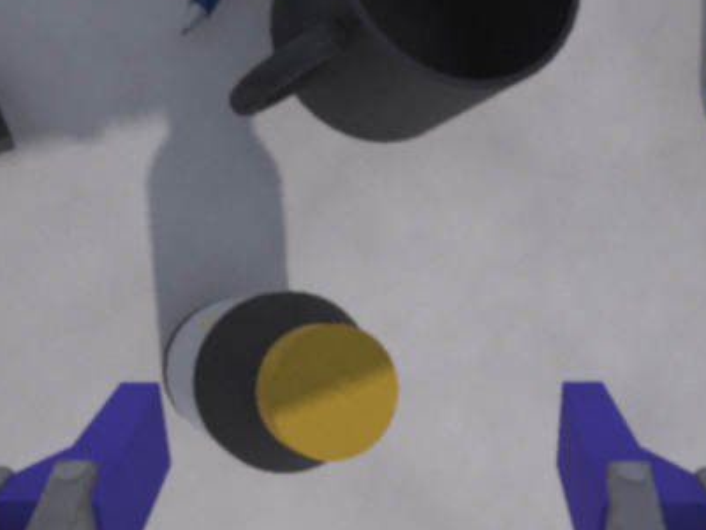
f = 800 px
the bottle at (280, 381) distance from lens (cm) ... 17.5
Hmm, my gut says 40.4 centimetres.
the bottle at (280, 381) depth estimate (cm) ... 17.5
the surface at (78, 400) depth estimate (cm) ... 27.9
